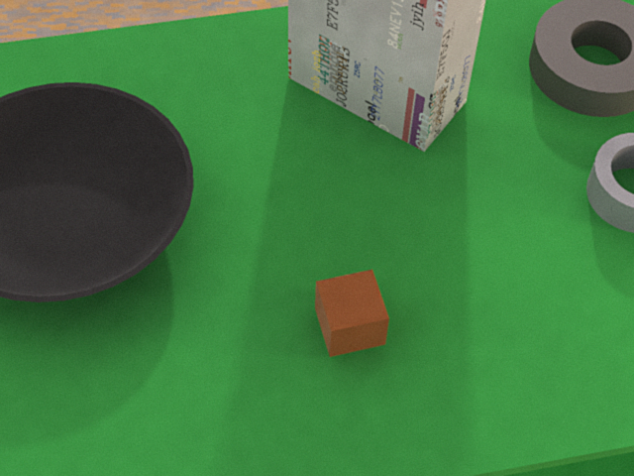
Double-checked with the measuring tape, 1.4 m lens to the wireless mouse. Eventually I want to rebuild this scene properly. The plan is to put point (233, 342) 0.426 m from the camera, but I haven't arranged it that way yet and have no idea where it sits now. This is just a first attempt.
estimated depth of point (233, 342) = 0.515 m
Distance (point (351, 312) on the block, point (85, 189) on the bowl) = 0.152 m
